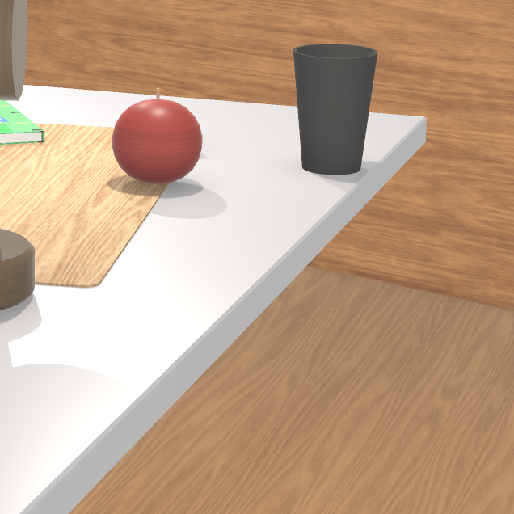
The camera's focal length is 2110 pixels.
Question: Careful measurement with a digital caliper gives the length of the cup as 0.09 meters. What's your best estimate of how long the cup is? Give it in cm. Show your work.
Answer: Actual span = 9.0 cm (as stated)
So the length is 9.0 cm.
